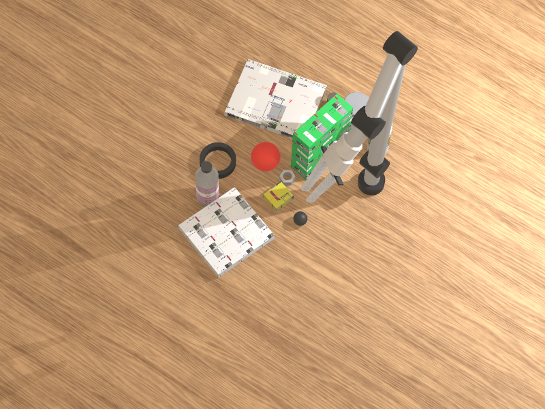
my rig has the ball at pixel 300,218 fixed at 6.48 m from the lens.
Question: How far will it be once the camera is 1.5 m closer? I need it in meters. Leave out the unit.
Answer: 4.98

